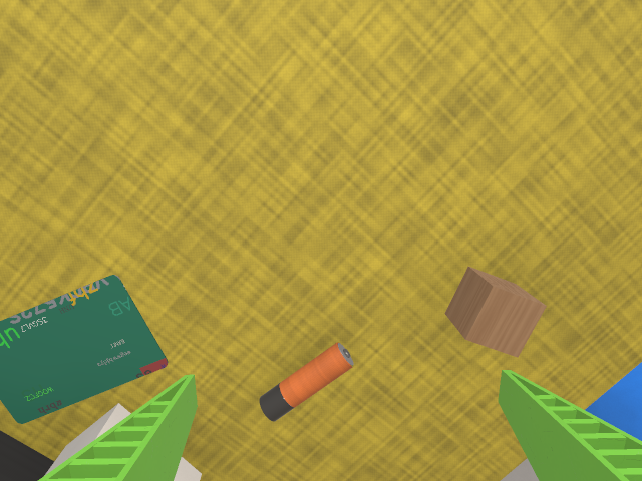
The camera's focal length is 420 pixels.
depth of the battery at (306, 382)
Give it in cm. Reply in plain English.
The scene depth at the battery at (306, 382) is 20.4 cm.
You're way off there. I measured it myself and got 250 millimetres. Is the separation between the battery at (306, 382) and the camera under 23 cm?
no
